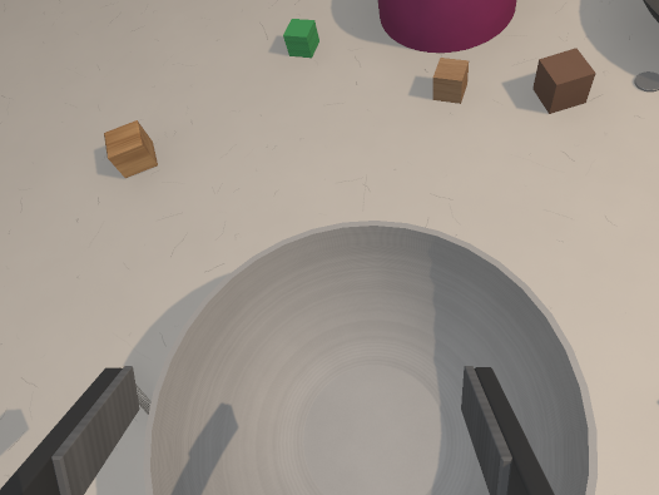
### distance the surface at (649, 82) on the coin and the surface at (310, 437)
About 32.6 cm, straight-line.

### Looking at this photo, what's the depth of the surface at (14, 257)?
Roughly 37.6 cm.

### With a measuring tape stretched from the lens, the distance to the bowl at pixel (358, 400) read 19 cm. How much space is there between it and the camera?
The camera is 19 cm from the bowl at pixel (358, 400).

